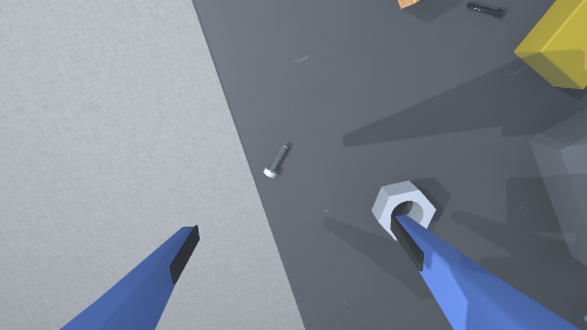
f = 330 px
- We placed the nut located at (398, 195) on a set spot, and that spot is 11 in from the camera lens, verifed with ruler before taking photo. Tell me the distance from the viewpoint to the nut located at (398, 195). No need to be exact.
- 11 in
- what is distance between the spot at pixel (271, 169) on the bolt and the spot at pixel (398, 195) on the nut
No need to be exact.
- Approx. 4 in
